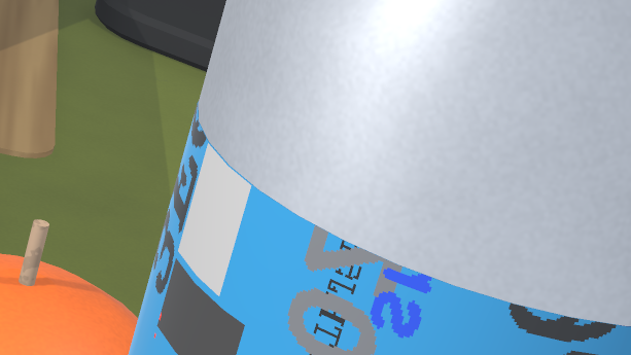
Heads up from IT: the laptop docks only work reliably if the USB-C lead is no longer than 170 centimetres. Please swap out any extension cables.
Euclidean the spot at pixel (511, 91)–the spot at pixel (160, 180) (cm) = 34.8
